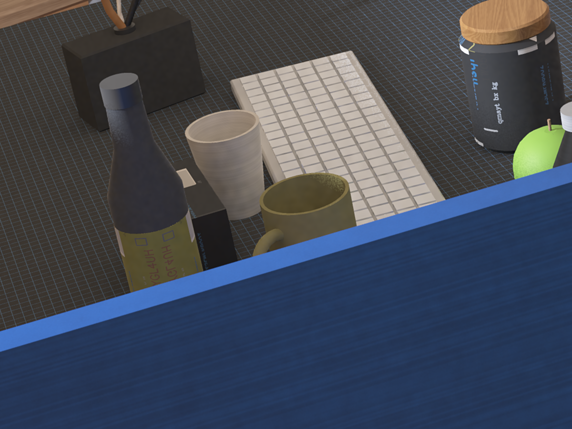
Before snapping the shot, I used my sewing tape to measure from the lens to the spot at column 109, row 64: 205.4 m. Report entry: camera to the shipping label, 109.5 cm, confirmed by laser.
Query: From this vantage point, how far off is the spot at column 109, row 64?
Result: It looks closer to 205.4 cm, so I'd double-check that 205.4 m.
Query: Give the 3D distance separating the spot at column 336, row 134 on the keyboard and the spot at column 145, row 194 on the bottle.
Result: 38.8 cm
